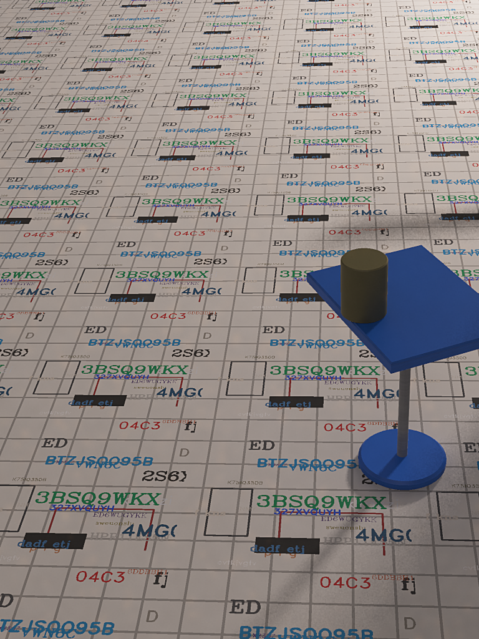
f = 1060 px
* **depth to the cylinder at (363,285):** 0.627 m
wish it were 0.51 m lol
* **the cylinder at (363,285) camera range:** 0.627 m
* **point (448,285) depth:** 0.674 m
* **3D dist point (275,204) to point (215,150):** 0.16 m
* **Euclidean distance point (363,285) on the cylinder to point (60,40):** 1.089 m
